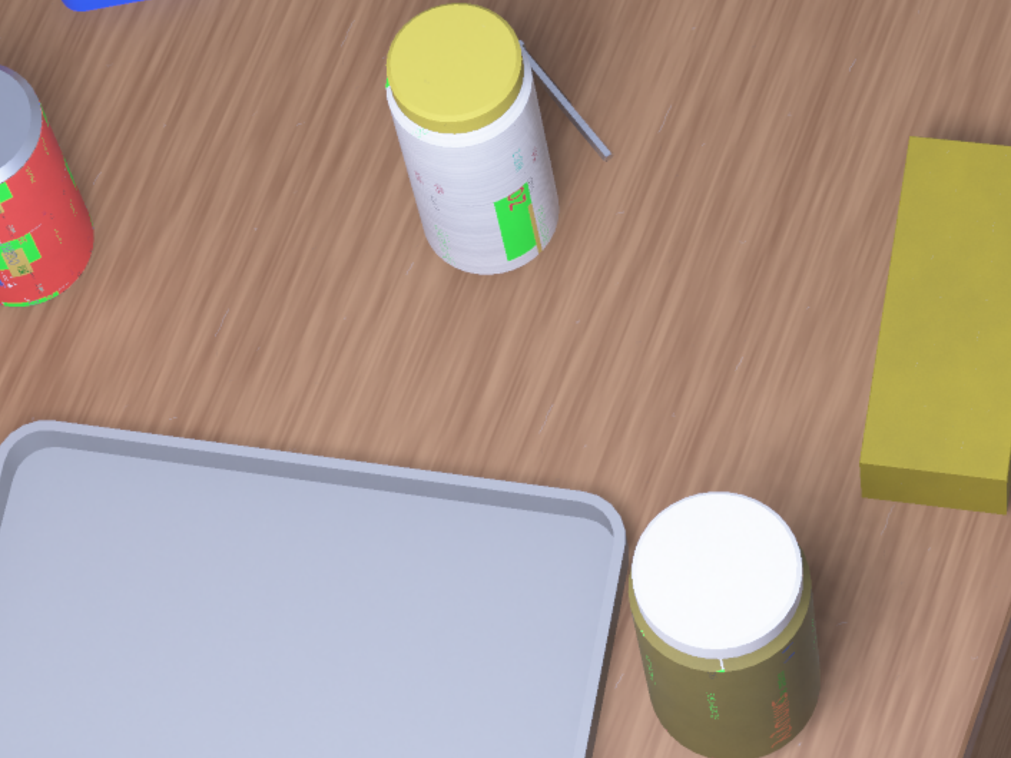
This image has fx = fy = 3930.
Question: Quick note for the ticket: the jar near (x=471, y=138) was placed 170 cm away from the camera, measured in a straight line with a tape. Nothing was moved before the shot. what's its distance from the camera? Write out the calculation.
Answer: Distance from the camera: about 170.0 cm (given)
There's nothing to calculate: the depth is 170.0 cm.
